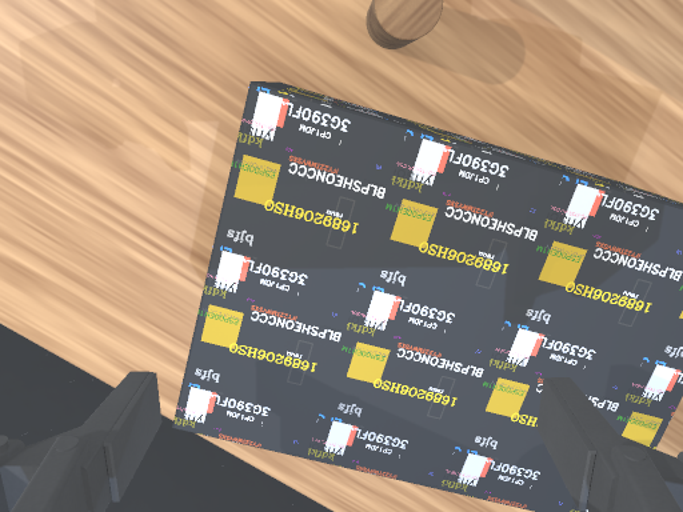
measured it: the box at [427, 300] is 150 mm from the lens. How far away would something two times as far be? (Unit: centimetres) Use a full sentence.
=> Going by the figure you gave, it's 30 centimetres.
